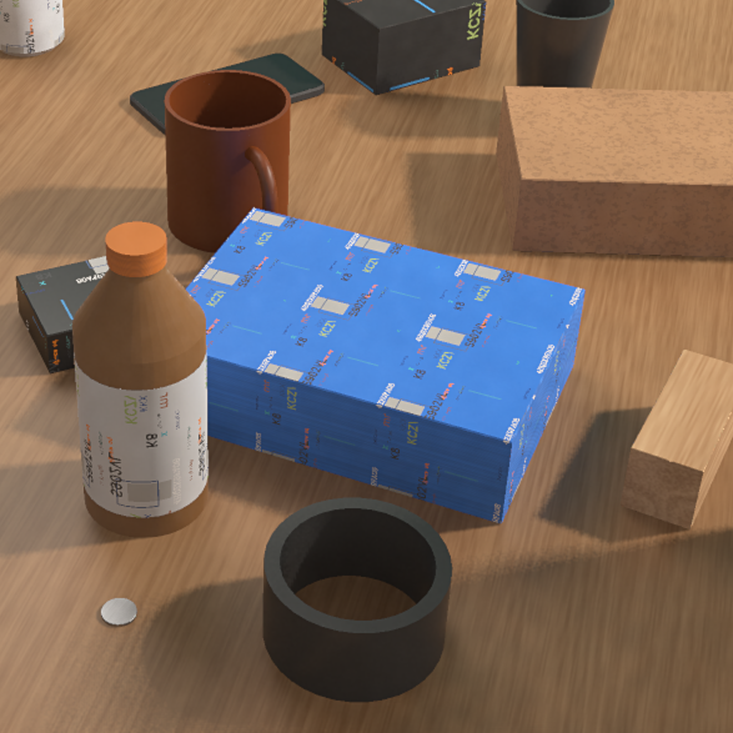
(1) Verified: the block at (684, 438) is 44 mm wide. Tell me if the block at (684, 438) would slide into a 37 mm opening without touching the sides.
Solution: Nope
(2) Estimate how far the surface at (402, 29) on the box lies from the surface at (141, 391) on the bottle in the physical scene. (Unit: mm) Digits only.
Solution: 534
